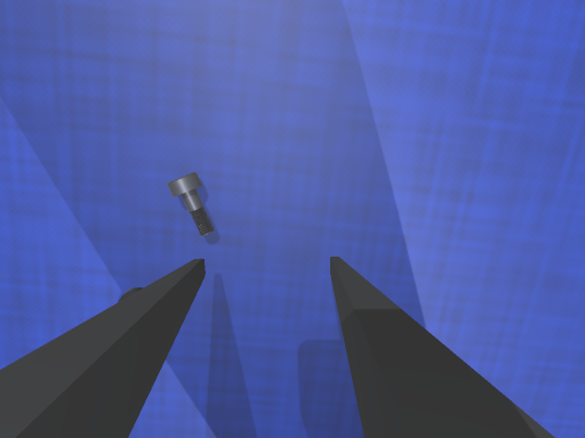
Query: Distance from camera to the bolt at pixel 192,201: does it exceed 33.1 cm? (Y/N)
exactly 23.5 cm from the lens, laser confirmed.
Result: N
